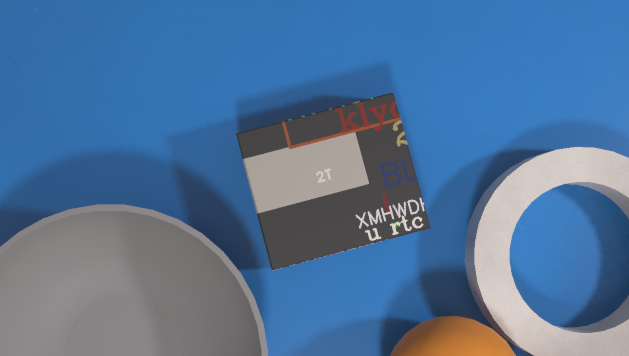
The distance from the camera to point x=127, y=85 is 18.5 inches.
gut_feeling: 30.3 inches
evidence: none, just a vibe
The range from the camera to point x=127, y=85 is 18.5 inches.
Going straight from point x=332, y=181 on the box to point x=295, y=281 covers 2.4 inches.
